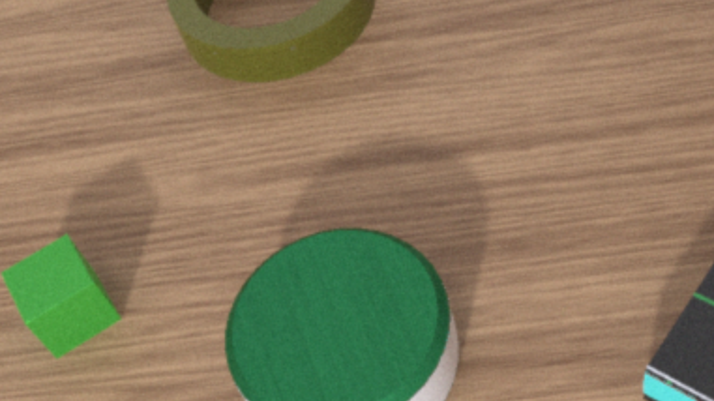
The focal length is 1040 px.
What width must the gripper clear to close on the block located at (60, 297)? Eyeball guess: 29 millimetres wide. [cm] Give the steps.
Depth ~ 41.3 cm
Edges: (23, 319), (96, 275)
Size in pixels = sqrt((96 - 23)**2 + (319 - 275)**2) = 85 px
Real size = depth * size in pixels / focal length = 41.3 * 85 / 1040 = 3.4 cm
